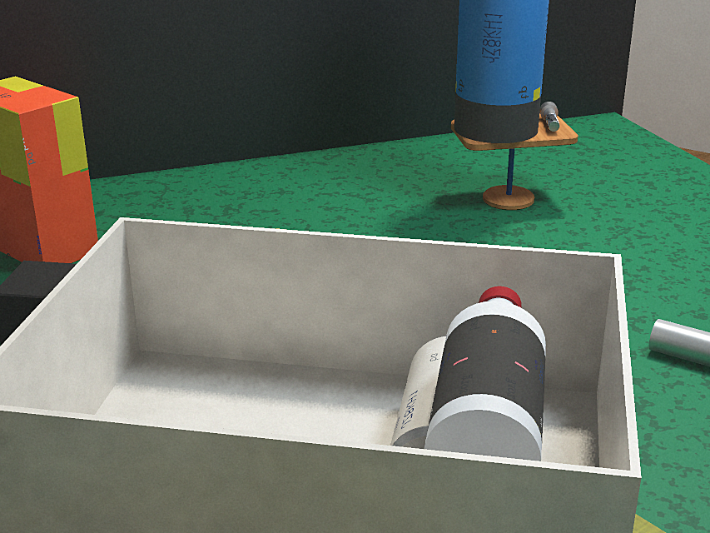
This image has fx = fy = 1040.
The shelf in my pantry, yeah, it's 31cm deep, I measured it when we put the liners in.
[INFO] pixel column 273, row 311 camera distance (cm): 82
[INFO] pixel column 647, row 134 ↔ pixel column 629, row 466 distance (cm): 87
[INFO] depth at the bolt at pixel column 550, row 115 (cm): 110
